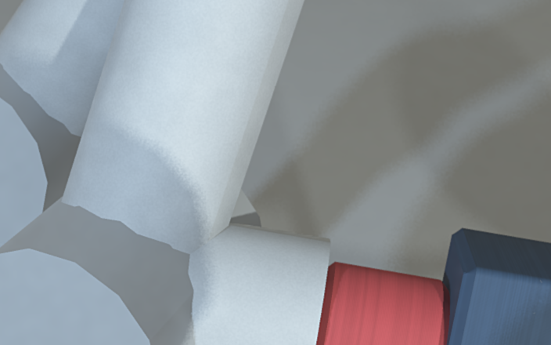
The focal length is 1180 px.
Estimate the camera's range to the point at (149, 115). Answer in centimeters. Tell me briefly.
About 38cm.
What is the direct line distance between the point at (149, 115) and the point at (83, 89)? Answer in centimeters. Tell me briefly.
Roughly 8.4cm in a straight line.
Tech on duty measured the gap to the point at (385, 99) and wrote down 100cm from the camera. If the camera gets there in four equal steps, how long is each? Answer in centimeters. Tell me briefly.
That would be 25cm.
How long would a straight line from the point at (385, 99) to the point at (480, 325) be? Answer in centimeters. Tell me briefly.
Straight line: 62.5cm.
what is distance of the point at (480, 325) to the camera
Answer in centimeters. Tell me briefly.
Depth: 38.6cm.
